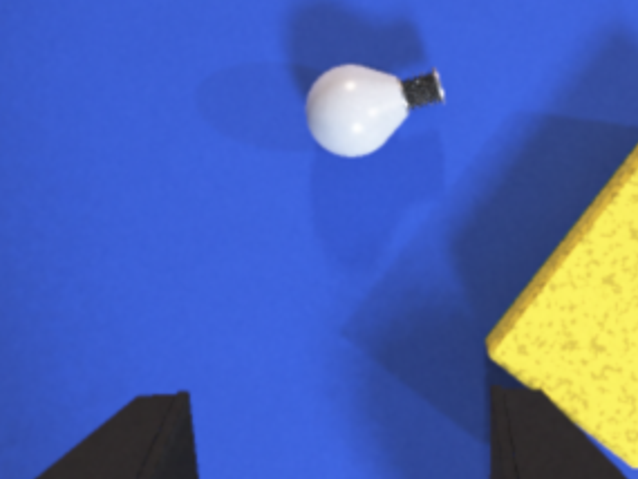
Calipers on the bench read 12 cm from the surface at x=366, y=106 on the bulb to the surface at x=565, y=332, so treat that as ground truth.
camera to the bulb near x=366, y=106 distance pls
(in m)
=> 0.405
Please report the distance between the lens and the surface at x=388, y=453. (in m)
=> 0.442
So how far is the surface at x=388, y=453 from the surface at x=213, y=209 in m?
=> 0.132
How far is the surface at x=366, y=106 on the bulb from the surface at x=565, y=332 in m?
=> 0.12
